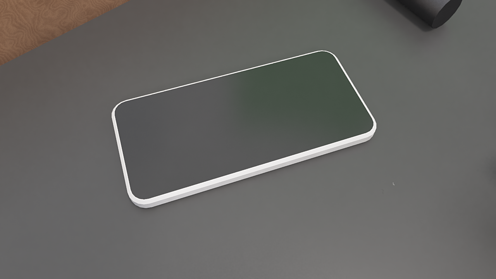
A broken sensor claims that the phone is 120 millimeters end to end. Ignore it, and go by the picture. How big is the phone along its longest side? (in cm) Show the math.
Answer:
Depth ~ 24.2 cm
Edge pixels: (120, 159), (354, 87)
Size in pixels = sqrt((354 - 120)**2 + (159 - 87)**2) = 245 px
Focal length ~ 410 px
Real size = depth * size in pixels / focal length = 24.2 * 245 / 410 = 14.5 cm
